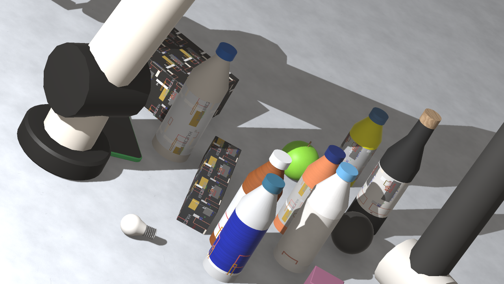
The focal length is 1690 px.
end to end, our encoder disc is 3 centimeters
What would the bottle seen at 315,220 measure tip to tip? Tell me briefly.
That's around 19 centimeters.
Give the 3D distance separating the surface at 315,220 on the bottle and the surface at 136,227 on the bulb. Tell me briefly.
About 27 centimeters apart.
